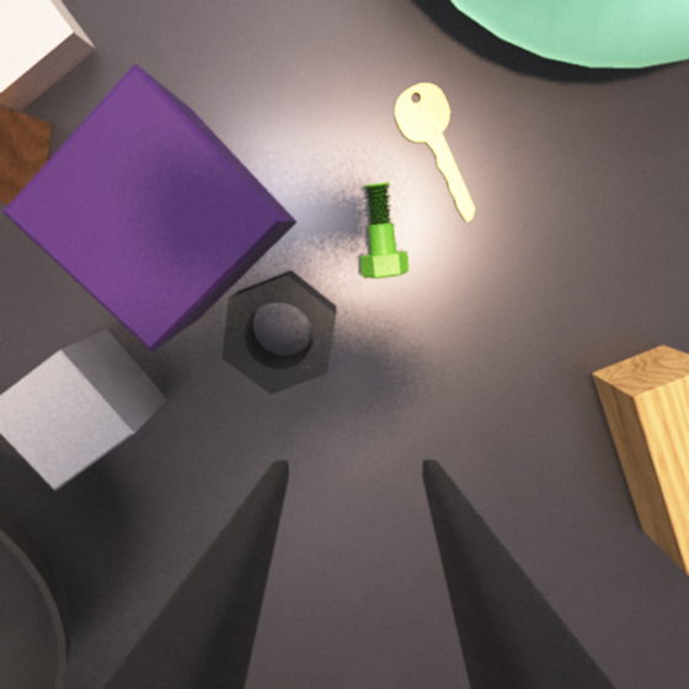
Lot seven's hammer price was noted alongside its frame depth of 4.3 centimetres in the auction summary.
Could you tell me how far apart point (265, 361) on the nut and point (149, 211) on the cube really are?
7.1 centimetres.

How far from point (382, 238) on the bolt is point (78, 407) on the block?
11.9 centimetres.

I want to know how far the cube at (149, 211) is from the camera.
13.9 centimetres.

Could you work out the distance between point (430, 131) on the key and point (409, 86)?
1.7 centimetres.

